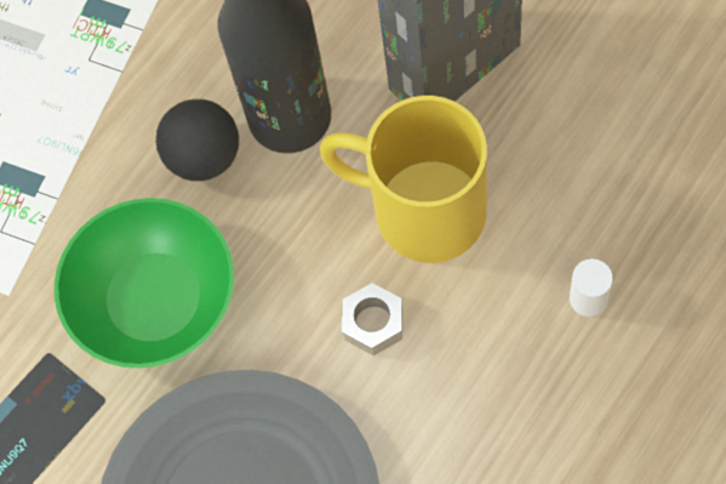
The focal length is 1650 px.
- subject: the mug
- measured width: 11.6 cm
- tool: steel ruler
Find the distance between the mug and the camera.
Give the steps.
Real span = 11.6 cm, as given
Endpoints: (375, 210), (480, 128)
Apparent span = √((480 - 375)² + (210 - 128)²) = 133 px
Depth = focal length × real span / apparent span = 1650 × 11.6 / 133 = 143.9 cm
